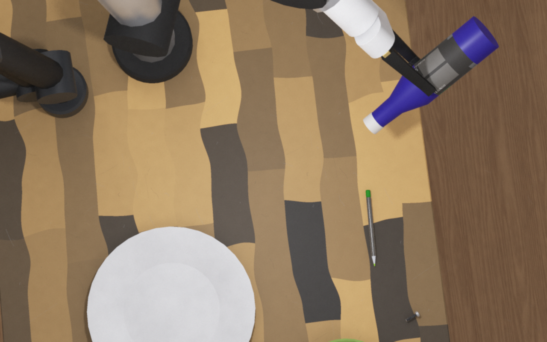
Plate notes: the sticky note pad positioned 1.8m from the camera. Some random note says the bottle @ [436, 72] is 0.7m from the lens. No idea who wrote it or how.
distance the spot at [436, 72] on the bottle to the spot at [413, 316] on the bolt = 0.4m
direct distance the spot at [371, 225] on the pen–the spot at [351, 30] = 0.4m
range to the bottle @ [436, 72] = 2.3m
